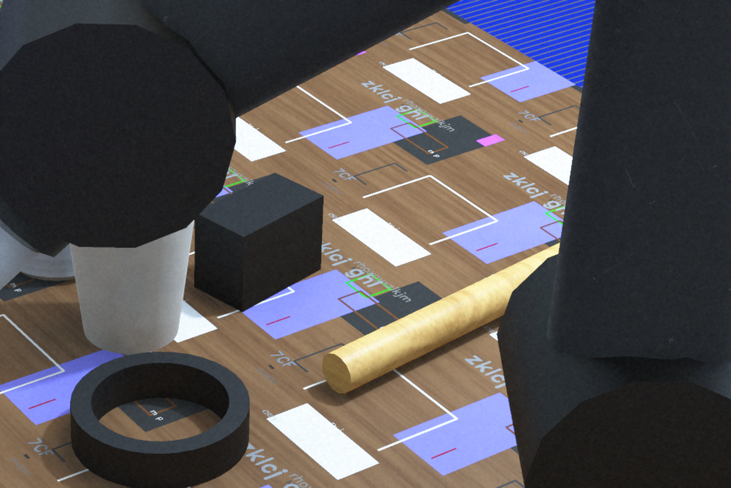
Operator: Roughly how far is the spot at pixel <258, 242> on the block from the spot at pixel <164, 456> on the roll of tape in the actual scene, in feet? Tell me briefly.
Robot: Close to 0.6 feet.
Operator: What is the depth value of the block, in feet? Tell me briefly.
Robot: 4.5 feet, roughly.
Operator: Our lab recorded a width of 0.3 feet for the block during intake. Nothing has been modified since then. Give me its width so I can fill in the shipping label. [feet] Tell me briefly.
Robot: 0.3 feet
